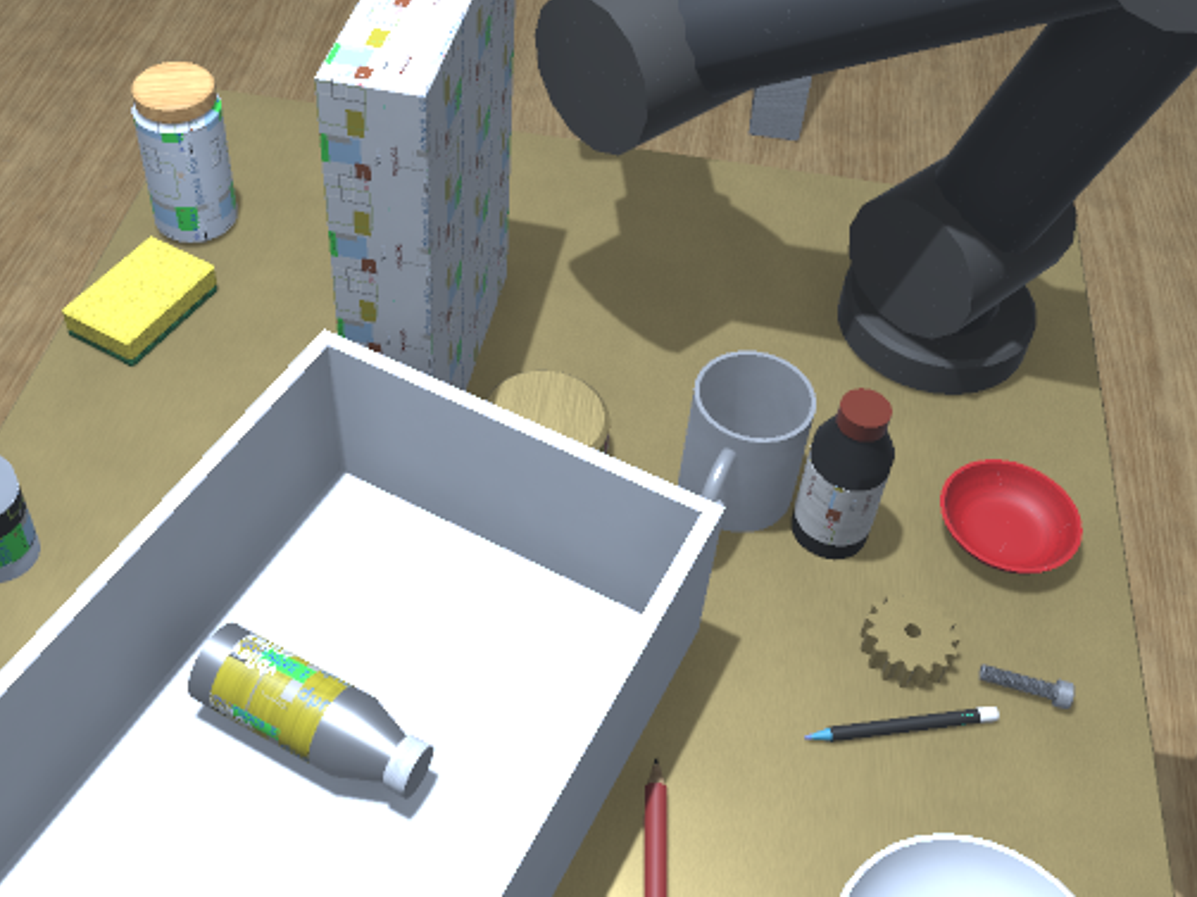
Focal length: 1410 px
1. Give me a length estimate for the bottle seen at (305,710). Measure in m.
0.137 meters
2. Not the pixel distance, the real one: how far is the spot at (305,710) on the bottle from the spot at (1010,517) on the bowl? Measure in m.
0.463 meters
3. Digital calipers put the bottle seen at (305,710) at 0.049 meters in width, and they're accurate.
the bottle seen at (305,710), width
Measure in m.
0.049 meters
